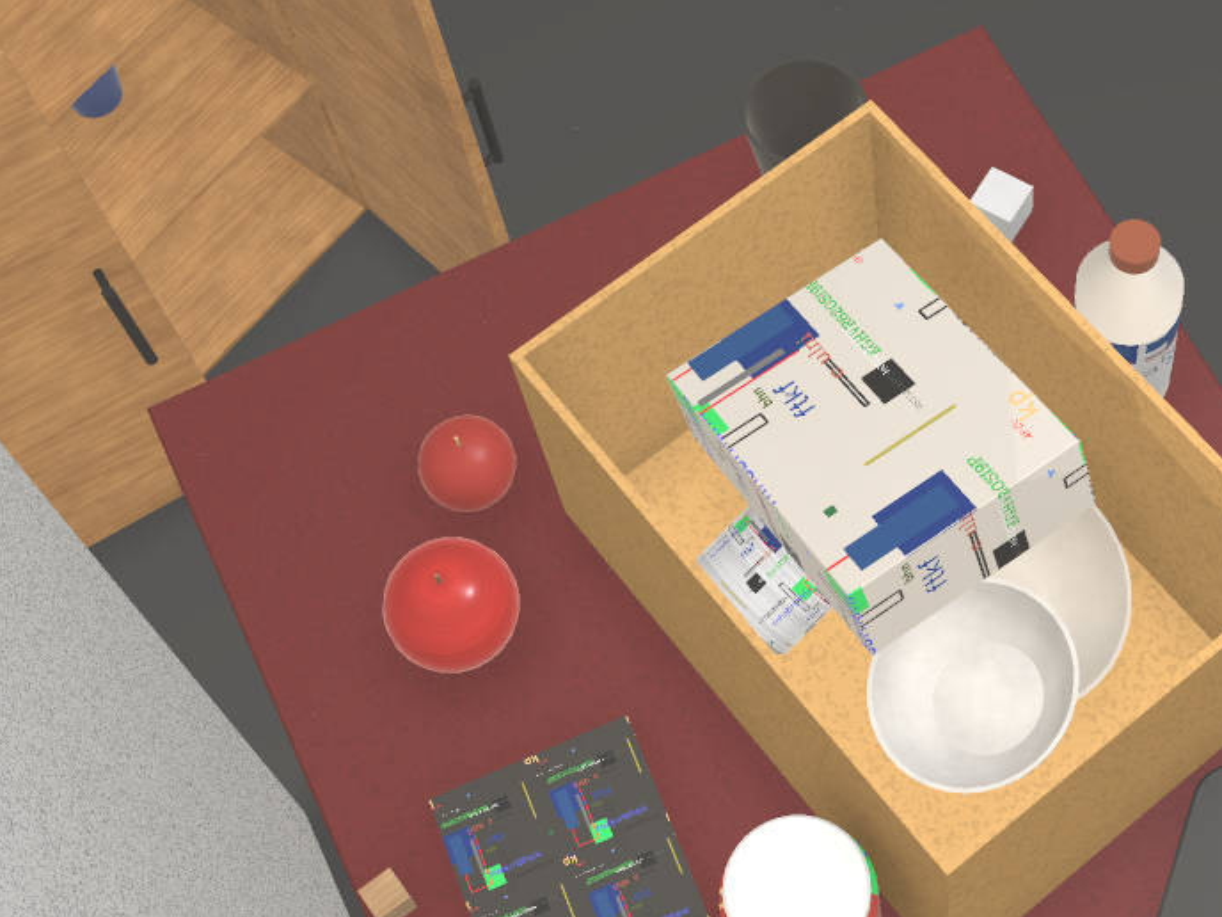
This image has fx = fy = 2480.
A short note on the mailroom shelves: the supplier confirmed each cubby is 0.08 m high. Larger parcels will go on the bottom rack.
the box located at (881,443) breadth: 0.16 m
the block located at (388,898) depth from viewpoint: 1.44 m
